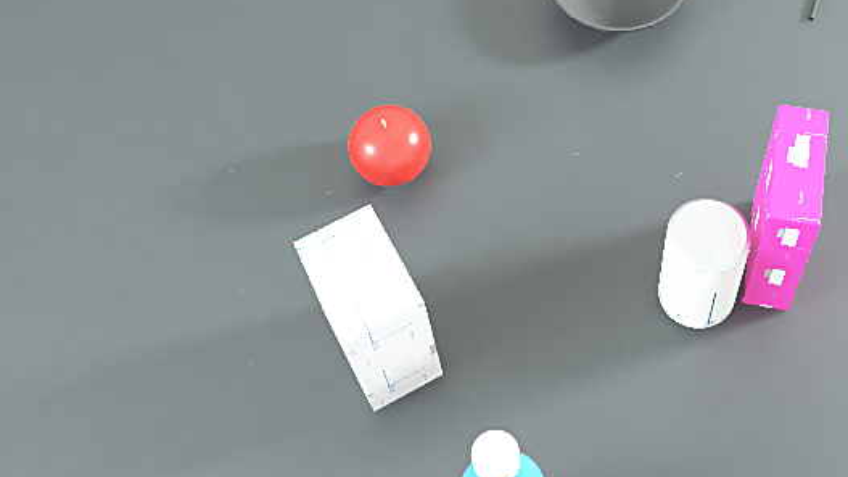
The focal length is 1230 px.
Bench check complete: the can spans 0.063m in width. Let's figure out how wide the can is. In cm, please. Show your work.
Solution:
Real size = 6.3 cm (as stated)
So the width is 6.3 cm.
